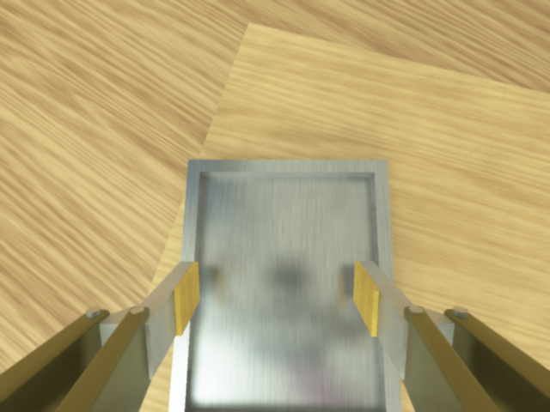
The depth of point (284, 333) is 182 millimetres.
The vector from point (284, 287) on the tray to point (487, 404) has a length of 123 millimetres.
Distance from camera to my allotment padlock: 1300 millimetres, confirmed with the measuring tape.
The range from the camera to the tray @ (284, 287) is 187 millimetres.
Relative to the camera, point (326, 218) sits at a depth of 194 millimetres.
